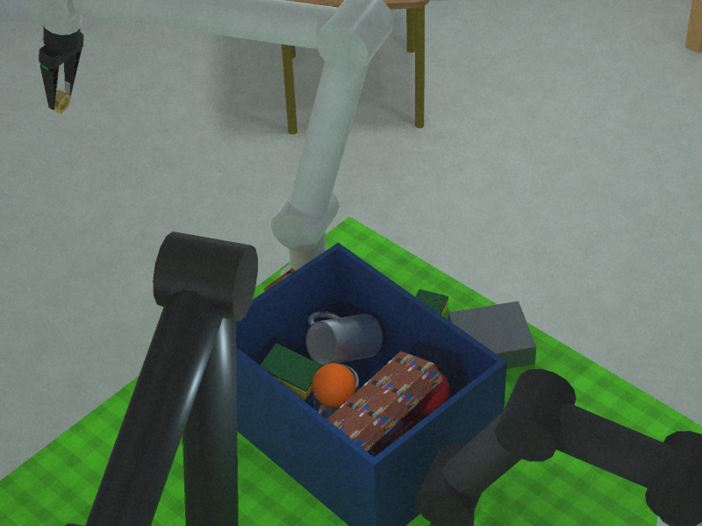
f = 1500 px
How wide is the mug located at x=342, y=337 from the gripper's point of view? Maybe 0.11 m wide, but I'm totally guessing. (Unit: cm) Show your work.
Depth ~ 256.3 cm
Opposite edges: (344, 317), (344, 361)
Size in pixels = 361 - 317 = 44 px
Physical size = depth * size in pixels / focal length = 256.3 * 44 / 1500 = 7.5 cm
